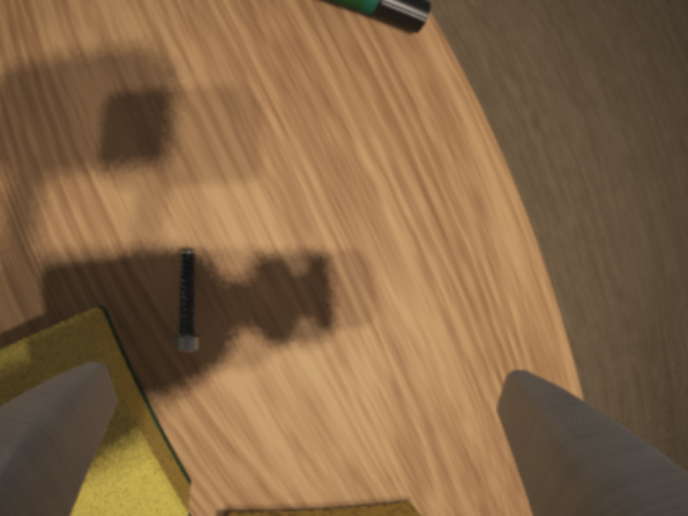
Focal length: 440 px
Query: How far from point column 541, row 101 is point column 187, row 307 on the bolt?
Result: It comes to 1.28 m.
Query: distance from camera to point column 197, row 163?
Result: Close to 0.2 m.
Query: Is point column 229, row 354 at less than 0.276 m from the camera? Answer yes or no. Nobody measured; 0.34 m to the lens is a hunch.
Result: yes
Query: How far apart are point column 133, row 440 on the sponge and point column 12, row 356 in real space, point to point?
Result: 0.065 m or so.
